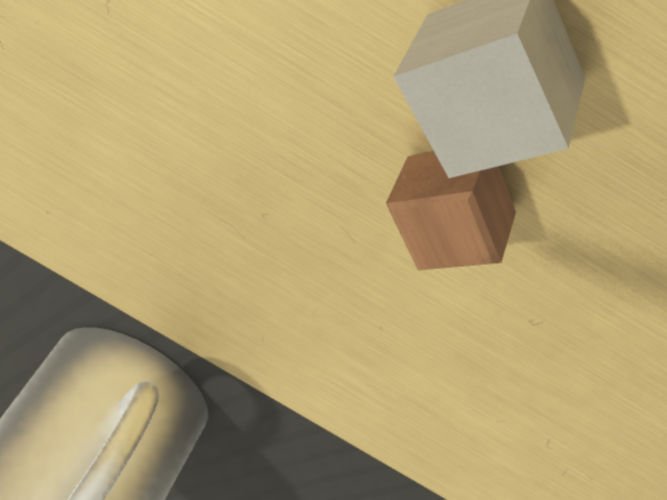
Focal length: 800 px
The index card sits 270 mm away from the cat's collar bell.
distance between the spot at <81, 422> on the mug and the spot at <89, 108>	124 mm
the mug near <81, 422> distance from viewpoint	302 mm
